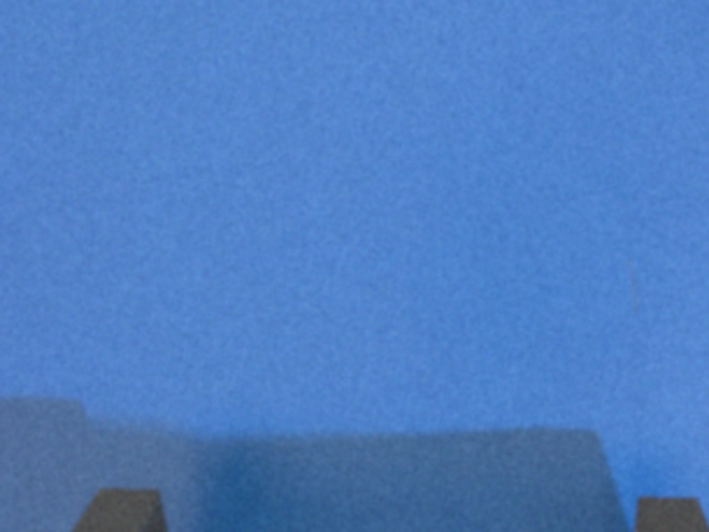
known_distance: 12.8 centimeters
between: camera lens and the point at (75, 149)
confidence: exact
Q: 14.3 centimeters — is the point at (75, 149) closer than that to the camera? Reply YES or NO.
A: YES.
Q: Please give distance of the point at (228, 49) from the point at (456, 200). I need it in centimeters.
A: 3.2
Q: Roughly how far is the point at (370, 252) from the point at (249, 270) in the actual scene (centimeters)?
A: 1.5
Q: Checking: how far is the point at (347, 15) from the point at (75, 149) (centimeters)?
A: 3.7
